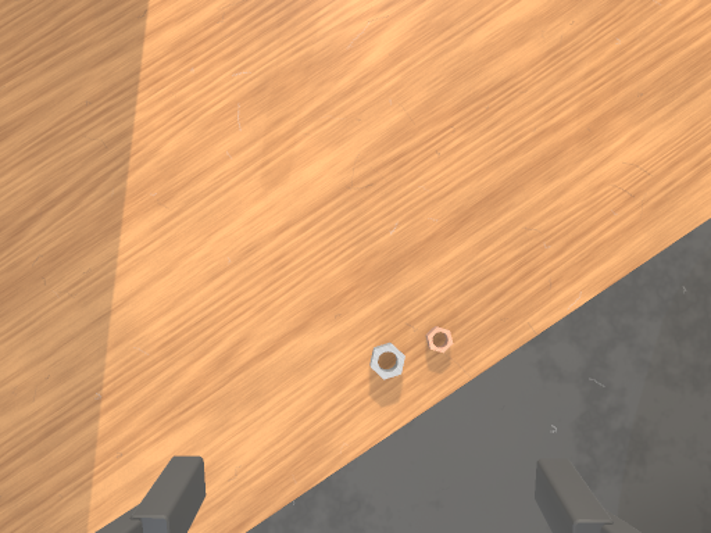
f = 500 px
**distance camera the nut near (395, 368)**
~20.3 cm

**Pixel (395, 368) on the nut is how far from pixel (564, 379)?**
~7.3 cm

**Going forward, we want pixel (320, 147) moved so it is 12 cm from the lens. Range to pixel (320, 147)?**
~21.2 cm

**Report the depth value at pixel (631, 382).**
~21.2 cm

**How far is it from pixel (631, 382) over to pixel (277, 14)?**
~21.9 cm

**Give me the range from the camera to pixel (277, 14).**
~21.4 cm

